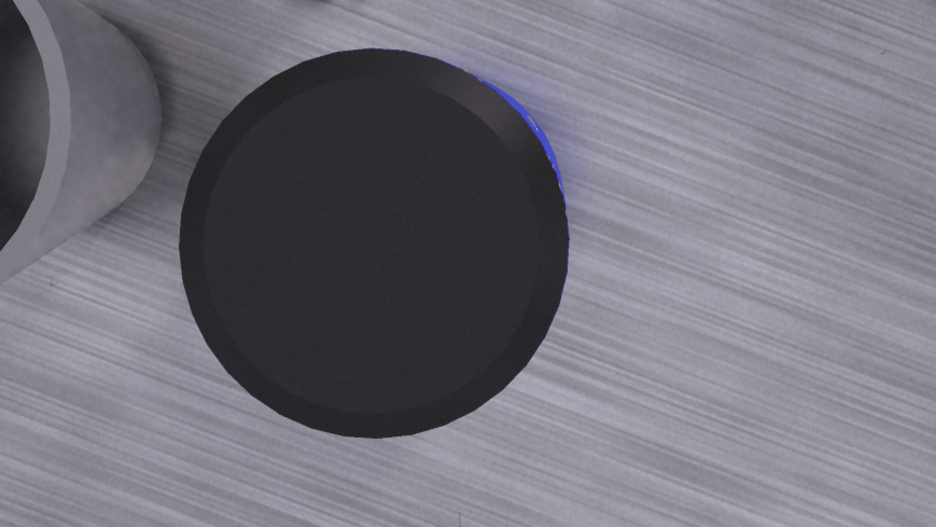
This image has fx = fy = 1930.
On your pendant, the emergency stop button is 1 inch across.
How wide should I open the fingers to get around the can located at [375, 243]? Roughly 2.1 inches
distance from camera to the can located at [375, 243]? Roughly 10.2 inches
